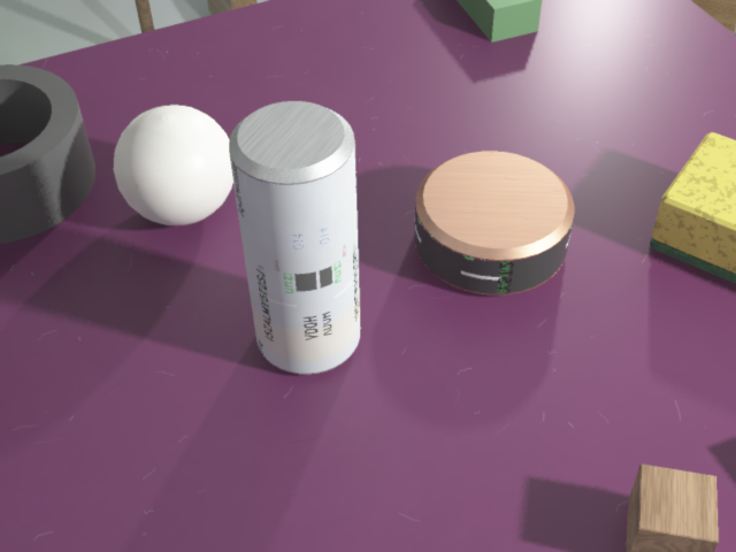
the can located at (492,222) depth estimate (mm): 526
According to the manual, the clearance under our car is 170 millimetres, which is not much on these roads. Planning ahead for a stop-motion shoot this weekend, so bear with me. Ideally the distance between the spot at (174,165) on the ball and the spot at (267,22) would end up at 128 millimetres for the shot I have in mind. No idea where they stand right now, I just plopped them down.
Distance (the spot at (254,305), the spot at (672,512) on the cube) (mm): 208
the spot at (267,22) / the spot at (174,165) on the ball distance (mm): 228
